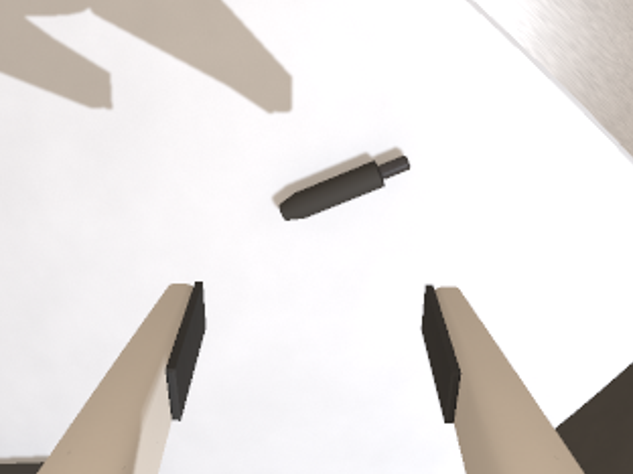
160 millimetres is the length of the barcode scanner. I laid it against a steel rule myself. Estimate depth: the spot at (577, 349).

around 273 millimetres

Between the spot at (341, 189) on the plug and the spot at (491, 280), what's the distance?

around 73 millimetres

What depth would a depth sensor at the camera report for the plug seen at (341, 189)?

around 234 millimetres

